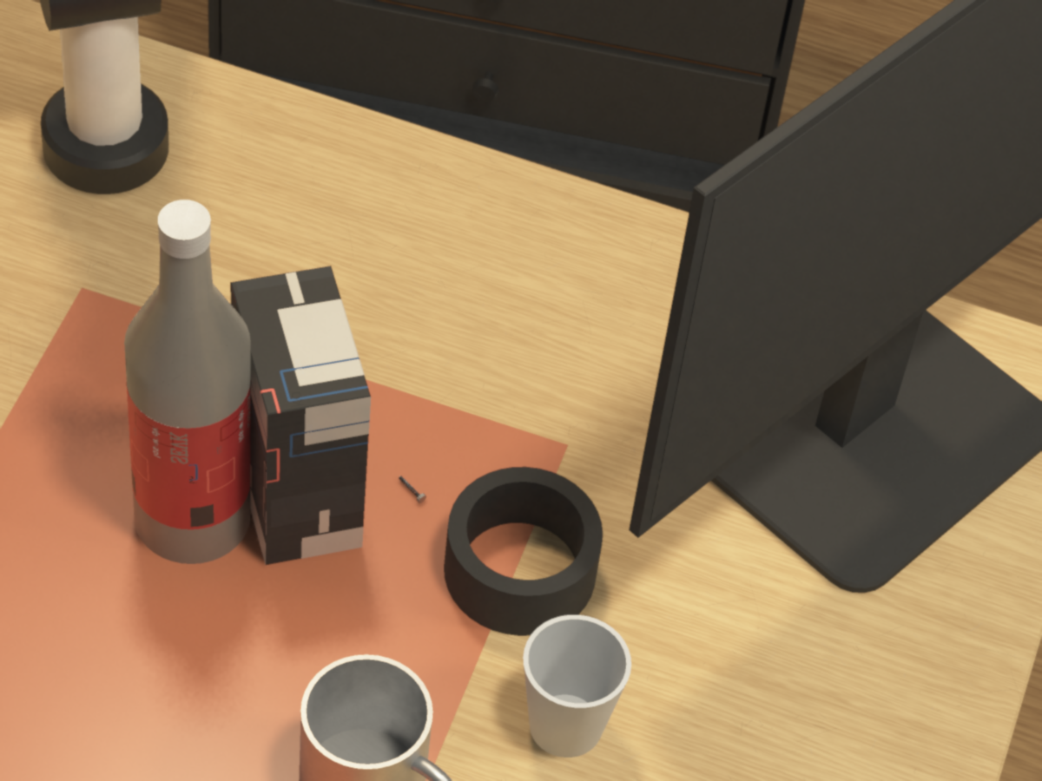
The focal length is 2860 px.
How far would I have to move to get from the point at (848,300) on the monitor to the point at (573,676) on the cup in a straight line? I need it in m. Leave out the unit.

0.3

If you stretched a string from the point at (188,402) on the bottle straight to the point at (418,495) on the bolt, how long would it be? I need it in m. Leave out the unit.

0.23

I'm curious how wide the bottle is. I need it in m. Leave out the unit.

0.07

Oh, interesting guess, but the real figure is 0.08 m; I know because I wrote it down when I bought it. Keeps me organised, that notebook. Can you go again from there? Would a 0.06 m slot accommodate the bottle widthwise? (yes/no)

no

